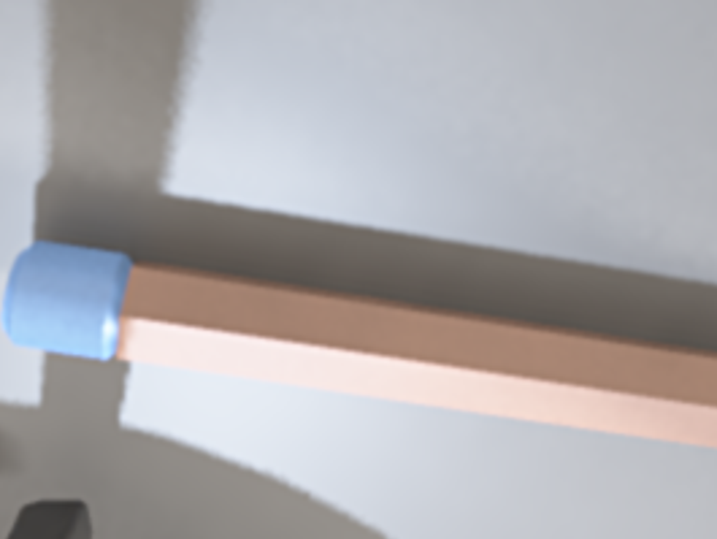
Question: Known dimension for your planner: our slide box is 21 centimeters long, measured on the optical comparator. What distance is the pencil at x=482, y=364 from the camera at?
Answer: 8.7 centimeters, roughly.

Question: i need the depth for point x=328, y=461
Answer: I'd say 10.5 centimeters.

